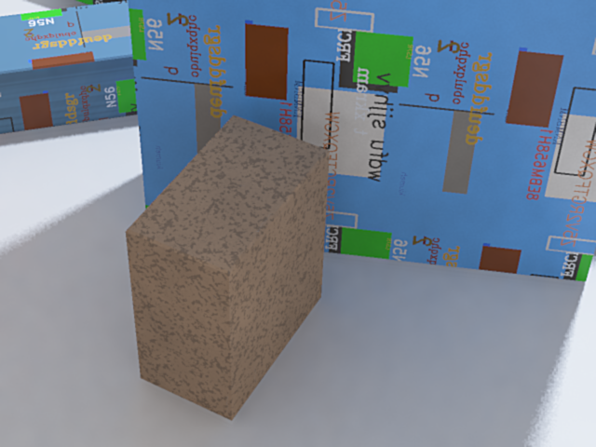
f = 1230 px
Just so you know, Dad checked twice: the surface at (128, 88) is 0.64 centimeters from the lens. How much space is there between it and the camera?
Roughly 57.3 centimeters. The 0.64 centimeters figure must have the wrong number or unit.
